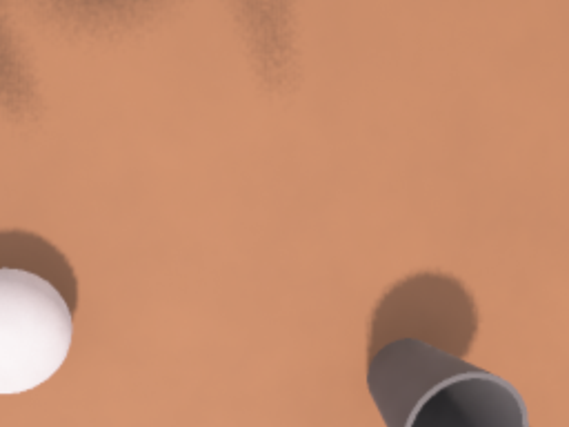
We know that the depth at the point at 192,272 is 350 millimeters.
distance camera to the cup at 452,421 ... 359 millimeters
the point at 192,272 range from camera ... 350 millimeters
